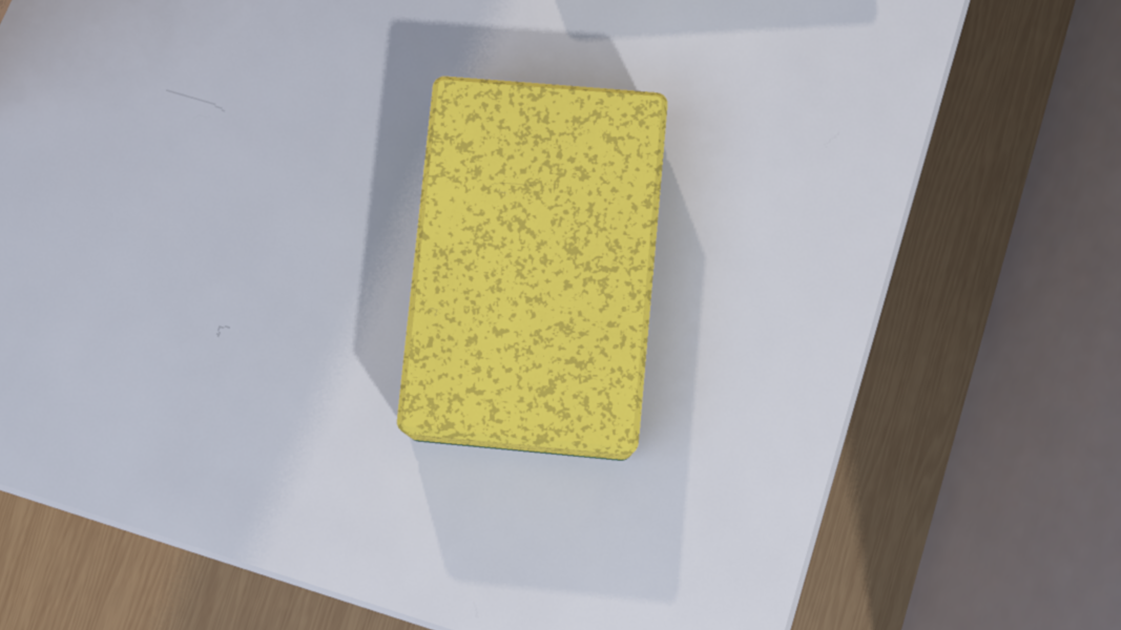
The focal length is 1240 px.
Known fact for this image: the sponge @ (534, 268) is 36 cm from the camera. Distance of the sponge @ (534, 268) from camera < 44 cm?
Yes.

